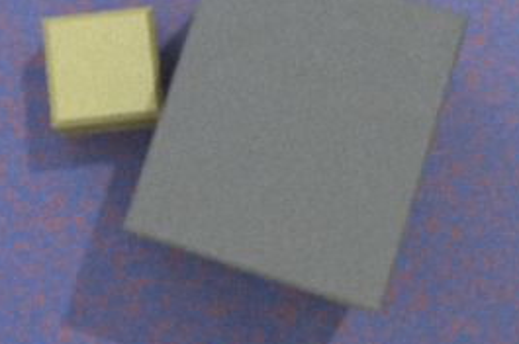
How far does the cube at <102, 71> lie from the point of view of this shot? 314 mm
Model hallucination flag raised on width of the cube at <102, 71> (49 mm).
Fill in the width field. 24 mm
